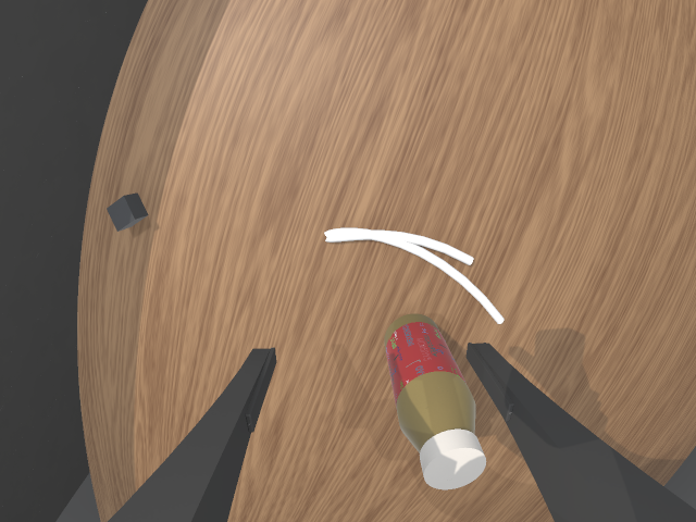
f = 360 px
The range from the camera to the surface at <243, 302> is 26.3 cm.
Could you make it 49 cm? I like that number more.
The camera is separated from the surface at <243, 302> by 26.3 cm.
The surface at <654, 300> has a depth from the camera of 26.5 cm.
